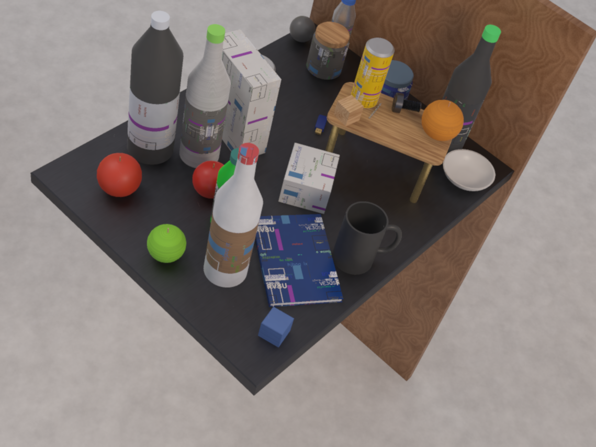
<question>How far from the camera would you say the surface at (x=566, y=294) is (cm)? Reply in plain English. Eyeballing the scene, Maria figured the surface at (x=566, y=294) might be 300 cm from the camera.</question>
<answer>Maybe 282 cm.</answer>
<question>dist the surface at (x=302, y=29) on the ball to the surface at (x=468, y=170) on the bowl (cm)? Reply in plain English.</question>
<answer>Somewhere around 48 cm.</answer>
